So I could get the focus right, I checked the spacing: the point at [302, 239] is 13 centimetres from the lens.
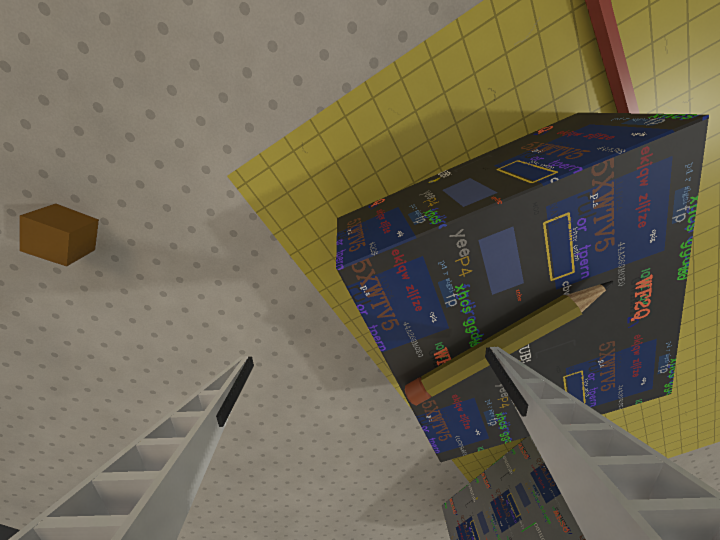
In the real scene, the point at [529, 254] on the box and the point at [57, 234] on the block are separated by 16 centimetres, point to point.
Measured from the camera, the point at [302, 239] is 13 centimetres away.
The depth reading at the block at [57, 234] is 11 centimetres.
